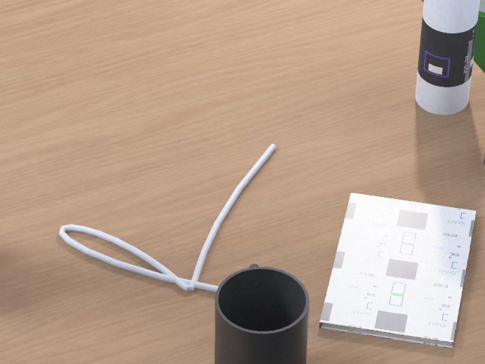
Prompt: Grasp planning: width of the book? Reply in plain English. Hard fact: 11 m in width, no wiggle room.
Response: That 11 m doesn't fit this picture. I'd estimate 0.13 m.

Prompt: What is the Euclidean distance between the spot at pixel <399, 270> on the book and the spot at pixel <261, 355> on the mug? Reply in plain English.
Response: approx 0.25 m

